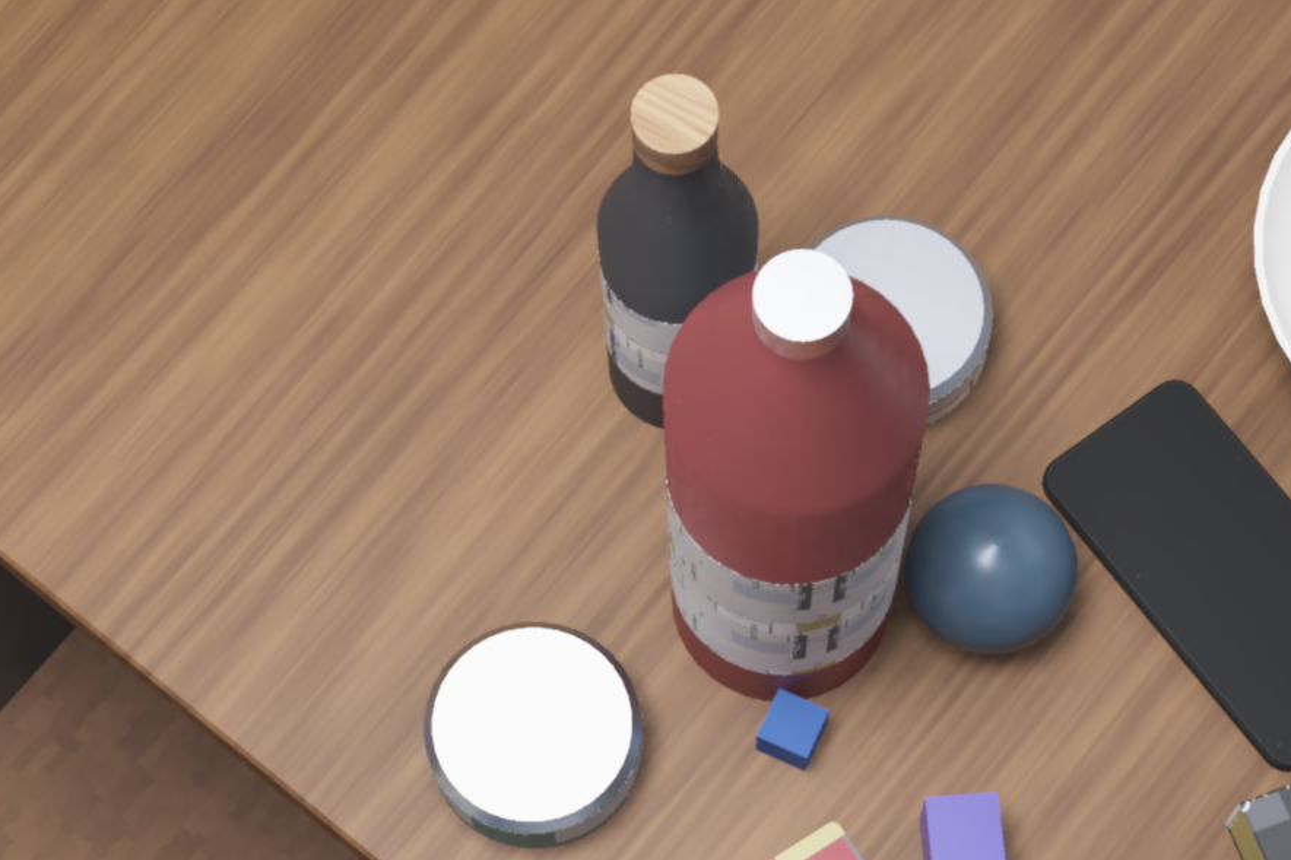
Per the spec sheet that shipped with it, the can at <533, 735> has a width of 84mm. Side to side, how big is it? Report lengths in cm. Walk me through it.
True size ≈ 8.4 cm (from the question)
Answer: 8.4 cm
